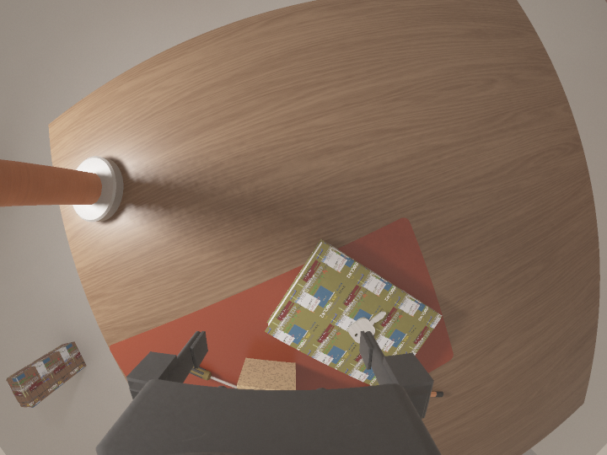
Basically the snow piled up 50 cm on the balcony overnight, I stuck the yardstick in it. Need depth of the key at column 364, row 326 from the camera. roughly 30.7 cm
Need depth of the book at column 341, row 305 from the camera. roughly 30.9 cm
